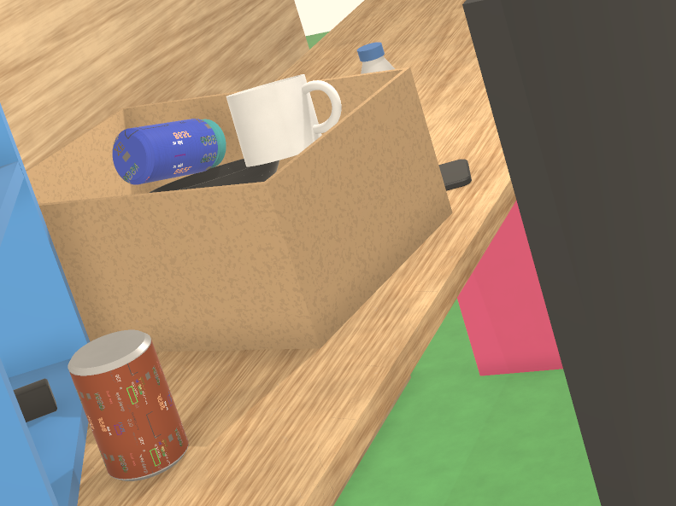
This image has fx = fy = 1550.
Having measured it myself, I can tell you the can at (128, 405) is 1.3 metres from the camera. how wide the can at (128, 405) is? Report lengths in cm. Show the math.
Distance = 130.0 cm (from the question)
Edge pixels: (88, 420), (170, 391)
Apparent size = √((170 − 88)² + (420 − 391)²) = 87 px
Real size = distance × apparent size / focal length = 130.0 × 87 / 1550 = 7.3 cm
